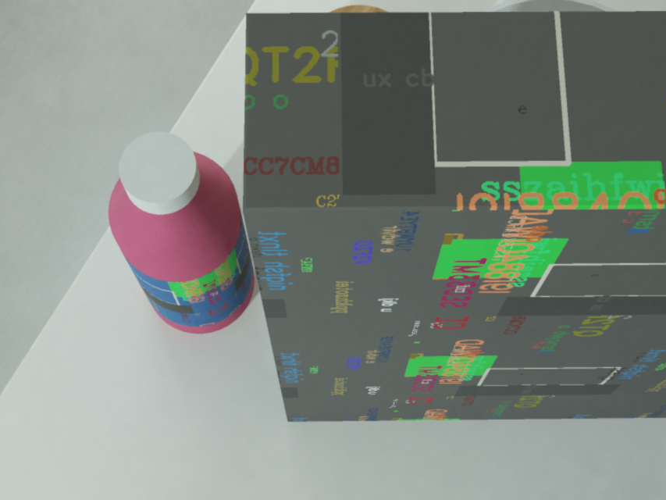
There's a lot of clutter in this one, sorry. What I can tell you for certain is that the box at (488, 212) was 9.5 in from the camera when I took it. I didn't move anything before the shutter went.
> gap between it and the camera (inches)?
9.5
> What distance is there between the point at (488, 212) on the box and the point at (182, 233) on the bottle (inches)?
7
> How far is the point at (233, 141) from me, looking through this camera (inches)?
20.6
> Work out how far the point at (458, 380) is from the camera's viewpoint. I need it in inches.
16
